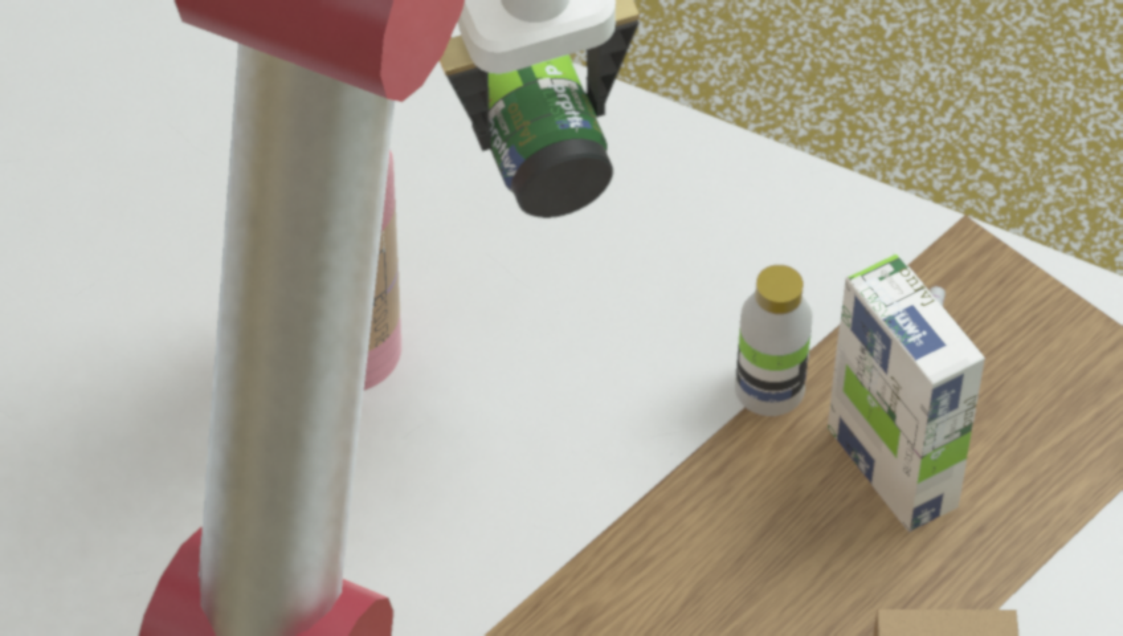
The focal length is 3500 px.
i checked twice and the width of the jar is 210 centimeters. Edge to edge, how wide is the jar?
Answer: 210 centimeters can't be right. It looks like about 6 centimeters.
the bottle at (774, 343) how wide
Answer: My estimate is 4 centimeters.
